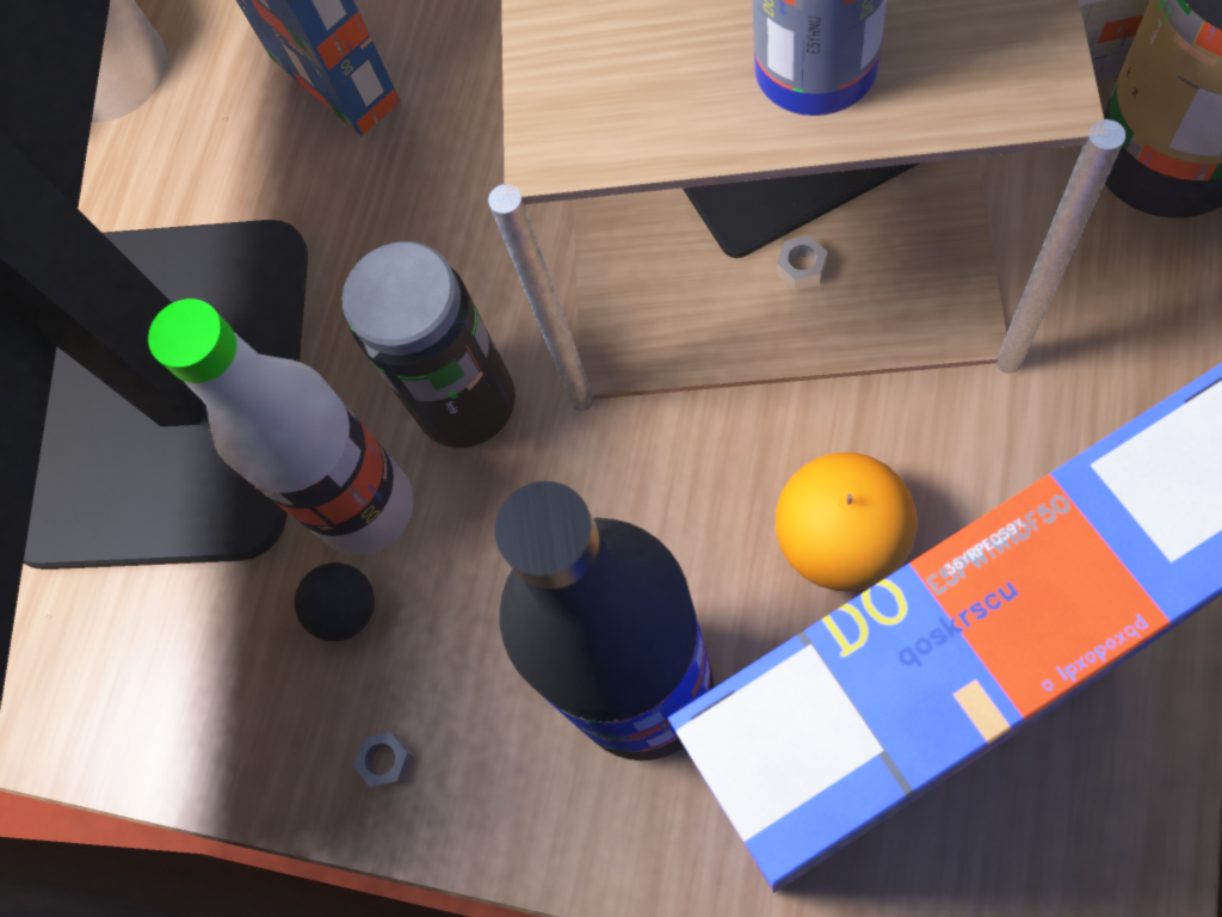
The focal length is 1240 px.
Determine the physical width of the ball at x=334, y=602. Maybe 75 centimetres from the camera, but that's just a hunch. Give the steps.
Distance ~ 66.1 cm
Edges: (294, 601), (374, 601)
Size in the image = 374 - 294 = 80 px
True size = distance * size in the image / focal length = 66.1 * 80 / 1240 = 4.3 cm
